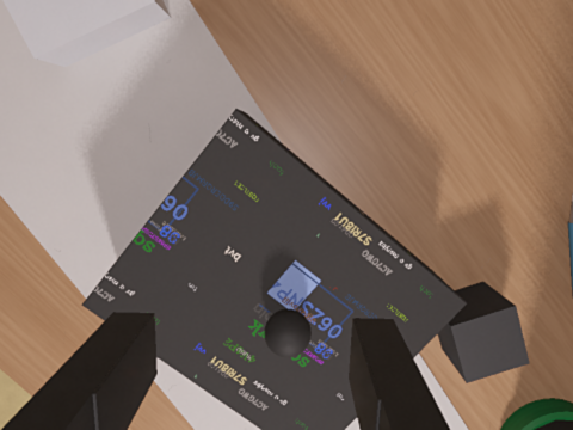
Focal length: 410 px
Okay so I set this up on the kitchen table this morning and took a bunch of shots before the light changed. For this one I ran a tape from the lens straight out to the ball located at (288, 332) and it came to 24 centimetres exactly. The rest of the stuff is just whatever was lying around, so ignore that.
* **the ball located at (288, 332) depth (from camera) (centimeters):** 24
